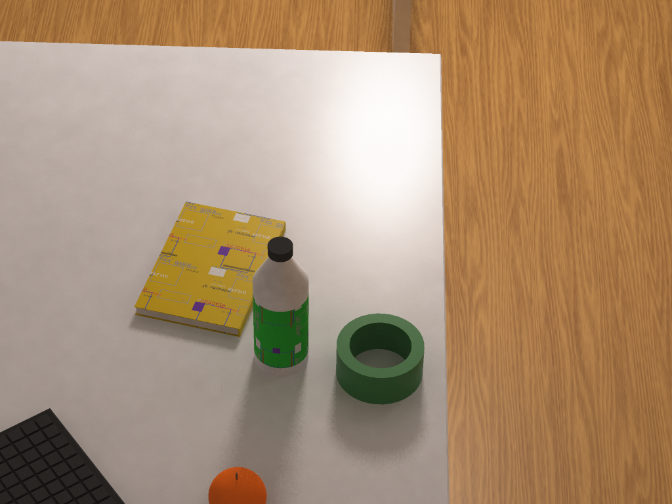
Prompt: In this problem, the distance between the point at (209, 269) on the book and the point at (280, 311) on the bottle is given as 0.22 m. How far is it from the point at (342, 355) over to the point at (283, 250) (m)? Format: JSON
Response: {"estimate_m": 0.16}

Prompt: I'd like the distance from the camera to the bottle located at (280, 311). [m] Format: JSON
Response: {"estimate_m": 2.24}

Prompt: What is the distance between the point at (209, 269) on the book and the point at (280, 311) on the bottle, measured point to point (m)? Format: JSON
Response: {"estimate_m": 0.22}

